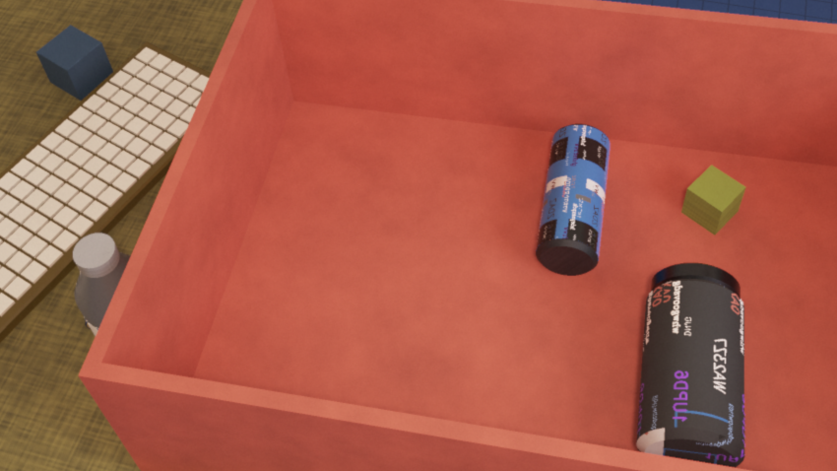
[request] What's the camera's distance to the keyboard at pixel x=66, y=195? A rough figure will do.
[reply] Roughly 96 centimetres
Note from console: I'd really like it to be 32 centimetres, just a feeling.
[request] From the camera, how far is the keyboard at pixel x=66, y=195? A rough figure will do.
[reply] Roughly 96 centimetres
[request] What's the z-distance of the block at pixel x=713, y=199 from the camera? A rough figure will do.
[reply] Roughly 90 centimetres
